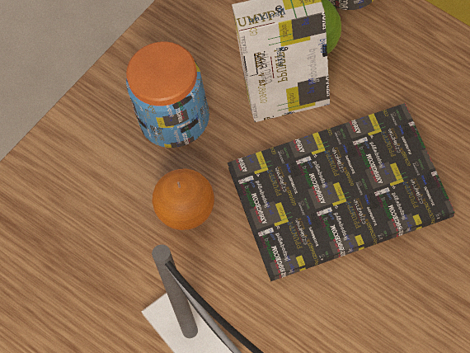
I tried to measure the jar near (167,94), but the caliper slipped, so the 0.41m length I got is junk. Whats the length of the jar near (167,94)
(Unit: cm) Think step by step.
Distance ≈ 141.2 cm
Endpoints: (151, 44), (185, 144)
Size in pixels = √((185 − 151)² + (144 − 44)²) = 106 px
Focal length ≈ 1270 px
Actual size = distance × size in pixels ÷ focal length = 141.2 × 106 ÷ 1270 = 11.8 cm
